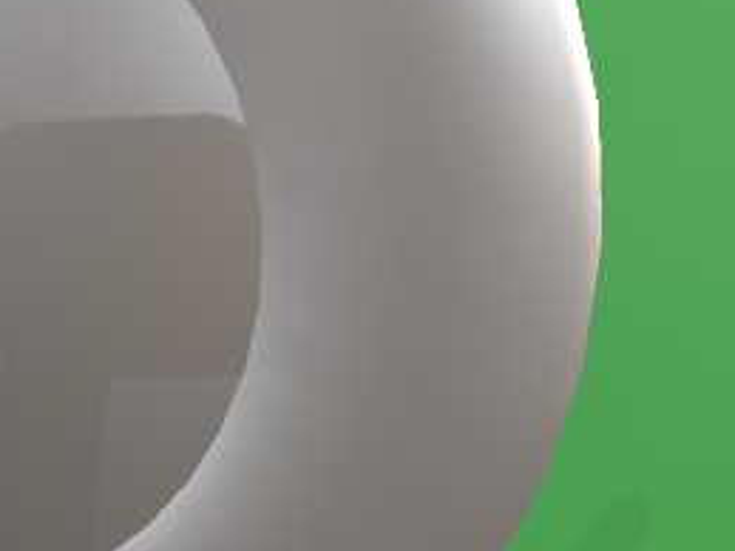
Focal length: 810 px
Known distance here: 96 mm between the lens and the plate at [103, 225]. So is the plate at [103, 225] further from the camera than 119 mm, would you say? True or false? false
